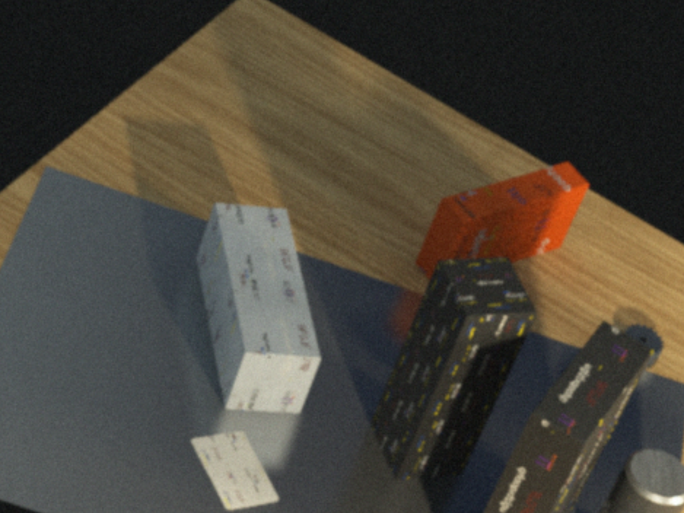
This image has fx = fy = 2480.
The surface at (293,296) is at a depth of 2.33 meters.
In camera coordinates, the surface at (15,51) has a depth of 3.69 meters.
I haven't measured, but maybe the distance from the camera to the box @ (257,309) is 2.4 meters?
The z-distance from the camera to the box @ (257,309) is 2.31 meters.
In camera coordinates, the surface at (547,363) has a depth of 2.48 meters.
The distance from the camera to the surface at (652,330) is 2.56 meters.
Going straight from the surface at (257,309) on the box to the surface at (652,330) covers 0.48 meters.
